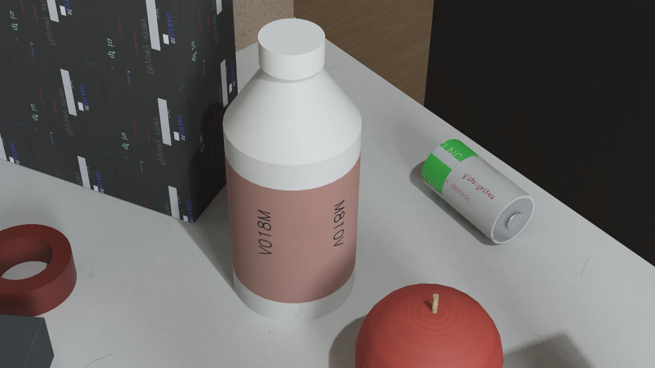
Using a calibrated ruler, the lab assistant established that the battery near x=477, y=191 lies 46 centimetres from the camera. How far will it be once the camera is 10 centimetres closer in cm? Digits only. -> 36
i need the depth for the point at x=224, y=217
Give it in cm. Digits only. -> 47.9
